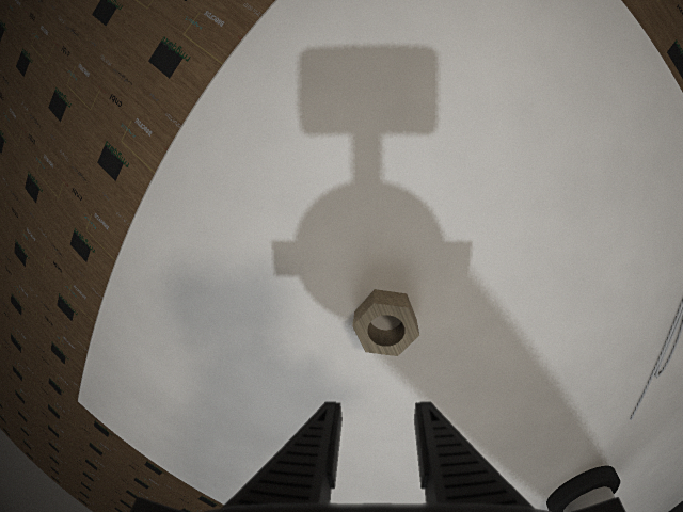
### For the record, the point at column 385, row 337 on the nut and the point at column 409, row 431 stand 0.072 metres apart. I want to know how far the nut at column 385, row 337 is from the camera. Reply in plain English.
0.144 metres from the camera.

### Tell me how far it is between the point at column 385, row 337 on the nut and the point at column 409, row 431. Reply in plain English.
The stated value is 0.072 metres.

